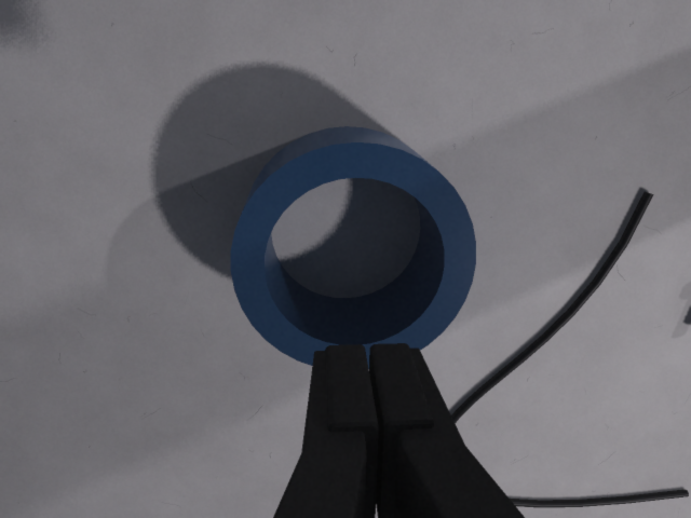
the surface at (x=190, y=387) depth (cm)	28
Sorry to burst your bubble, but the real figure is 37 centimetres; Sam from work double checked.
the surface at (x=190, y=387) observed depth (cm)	37
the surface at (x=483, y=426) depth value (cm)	40
